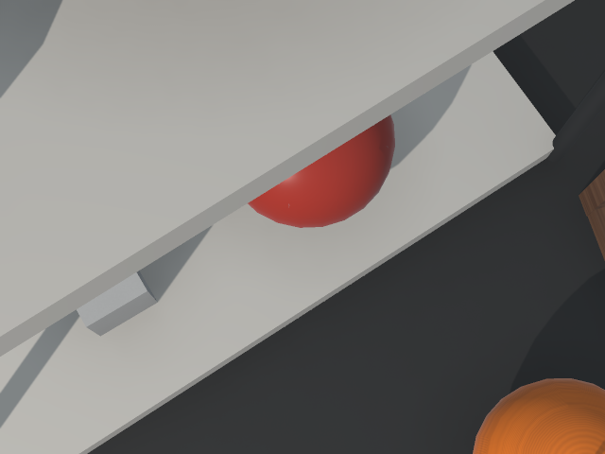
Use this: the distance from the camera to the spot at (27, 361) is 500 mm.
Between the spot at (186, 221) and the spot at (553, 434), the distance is 252 mm.
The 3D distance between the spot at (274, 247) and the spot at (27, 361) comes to 140 mm.
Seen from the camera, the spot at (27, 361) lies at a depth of 500 mm.
